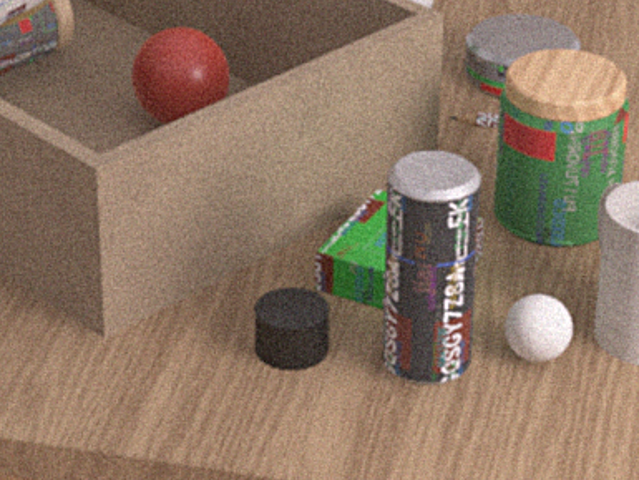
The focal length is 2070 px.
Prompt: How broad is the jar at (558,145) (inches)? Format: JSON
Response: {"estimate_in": 3.2}

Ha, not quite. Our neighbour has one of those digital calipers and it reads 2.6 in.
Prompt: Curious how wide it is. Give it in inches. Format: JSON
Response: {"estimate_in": 2.6}

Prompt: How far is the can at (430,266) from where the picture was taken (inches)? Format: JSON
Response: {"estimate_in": 37.5}

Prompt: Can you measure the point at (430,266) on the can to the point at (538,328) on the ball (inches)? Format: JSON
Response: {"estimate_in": 2.8}

